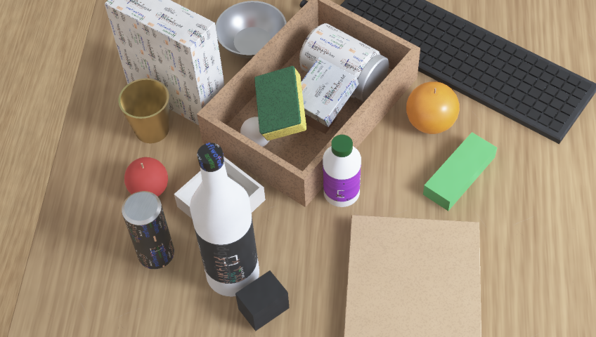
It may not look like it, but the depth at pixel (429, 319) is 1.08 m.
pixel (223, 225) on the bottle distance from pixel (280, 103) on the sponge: 0.24 m.
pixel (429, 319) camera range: 1.08 m.
